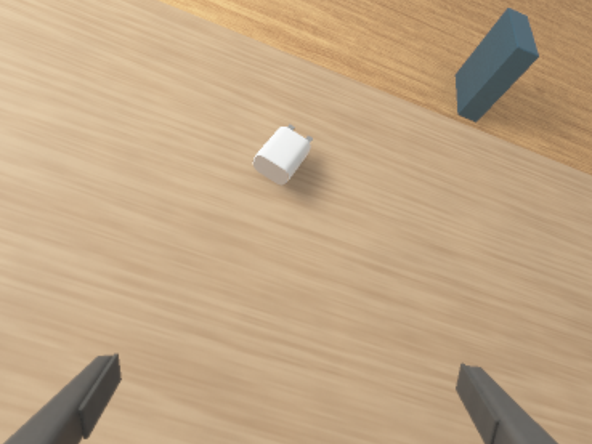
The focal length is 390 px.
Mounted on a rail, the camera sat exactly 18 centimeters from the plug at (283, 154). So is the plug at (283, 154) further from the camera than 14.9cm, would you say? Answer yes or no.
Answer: Yes
